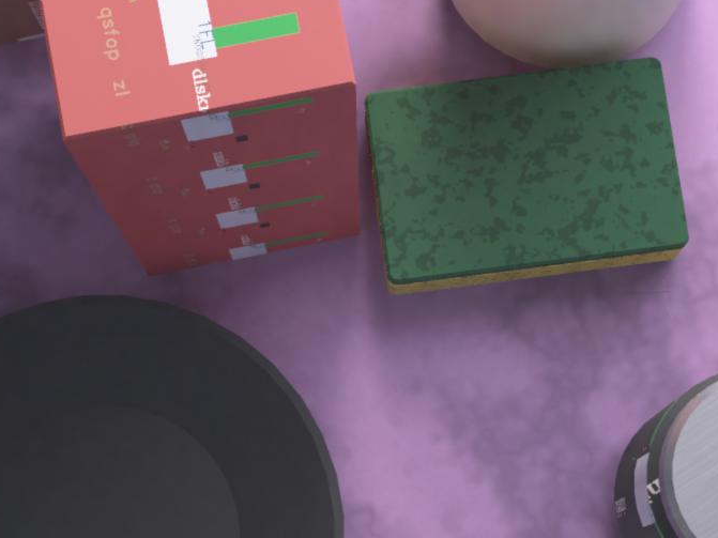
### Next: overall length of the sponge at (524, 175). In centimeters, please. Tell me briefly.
close to 9.4 centimeters

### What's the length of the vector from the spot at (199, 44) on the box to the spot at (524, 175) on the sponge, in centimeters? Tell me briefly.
Roughly 19.6 centimeters in a straight line.

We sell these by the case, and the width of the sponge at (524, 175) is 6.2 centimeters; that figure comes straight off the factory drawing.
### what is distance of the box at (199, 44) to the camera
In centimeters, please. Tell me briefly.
It's 50.3 centimeters away.

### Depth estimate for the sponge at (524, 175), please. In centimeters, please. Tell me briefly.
That's 67 centimeters.

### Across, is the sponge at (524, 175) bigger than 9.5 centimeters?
No.

